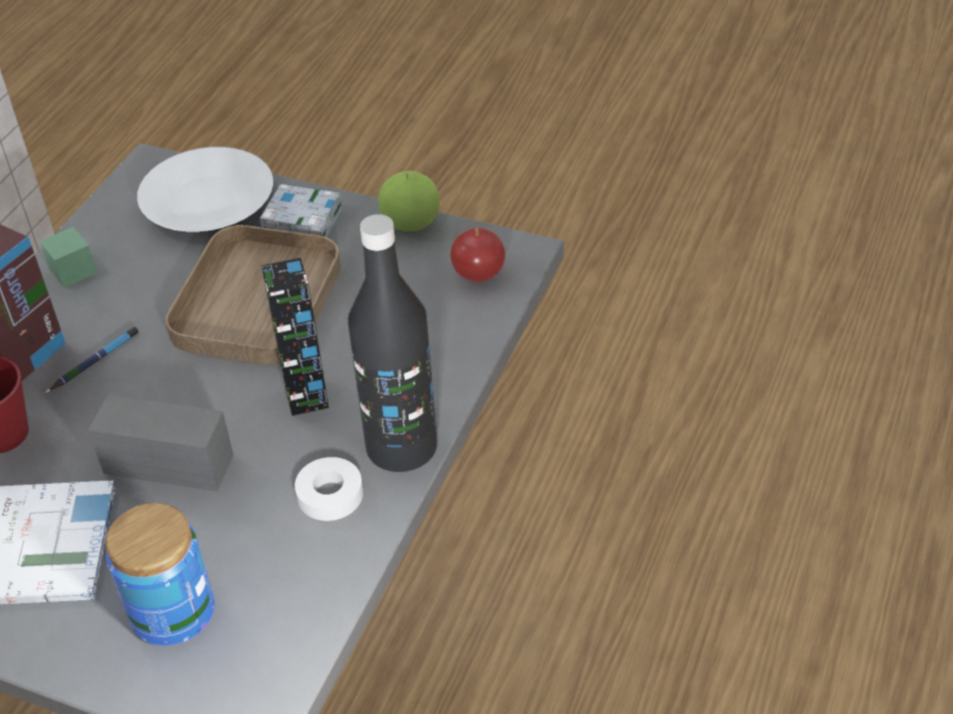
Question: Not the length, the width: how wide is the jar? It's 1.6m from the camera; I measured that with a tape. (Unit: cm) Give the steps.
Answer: Depth = 160.0 cm, as given
Edges: (116, 588), (203, 559)
Size in the image = sqrt((203 - 116)^2 + (588 - 559)^2) = 92 px
Focal length ≈ 1370 px
Real size = depth * size in the image / focal length = 160.0 * 92 / 1370 = 10.7 cm
